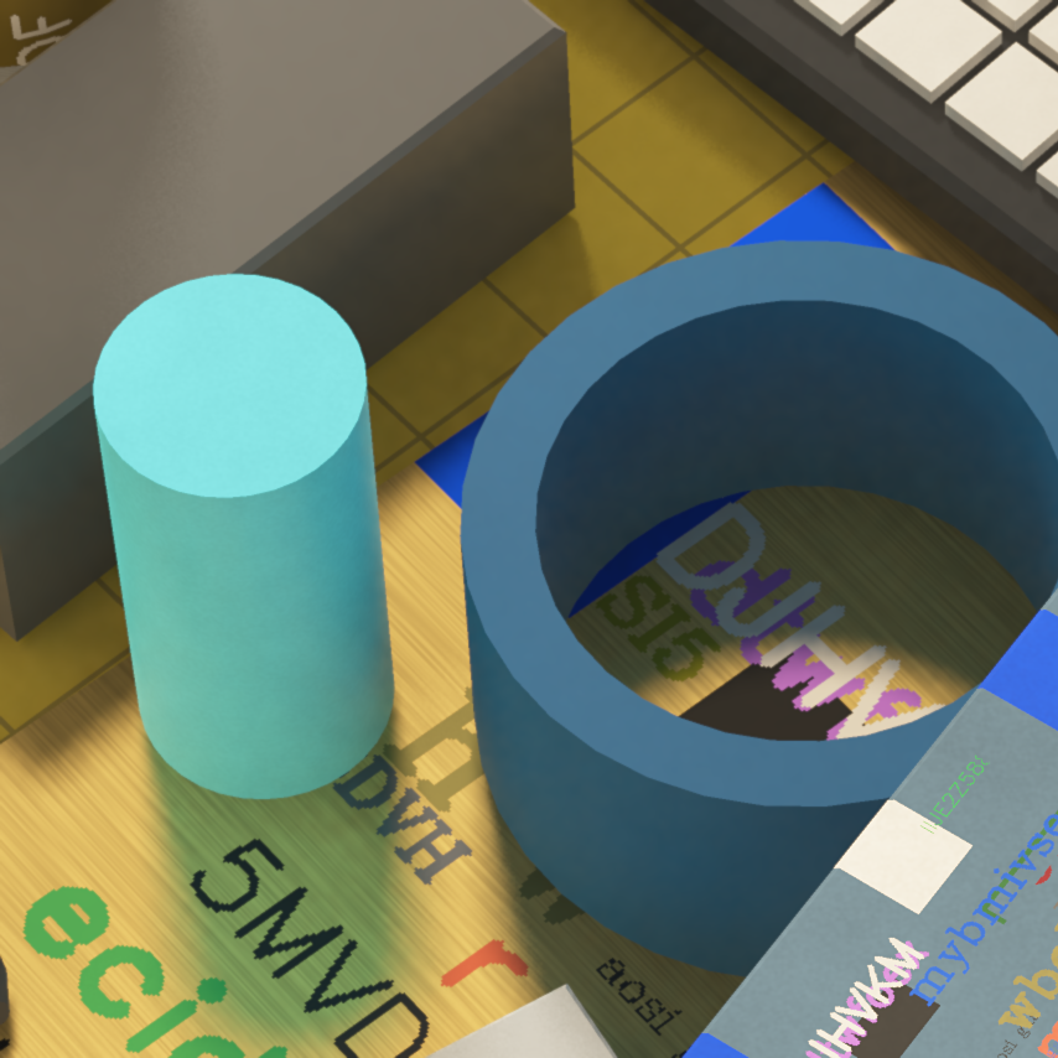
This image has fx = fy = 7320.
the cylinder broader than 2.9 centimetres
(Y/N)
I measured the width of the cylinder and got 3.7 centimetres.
Y
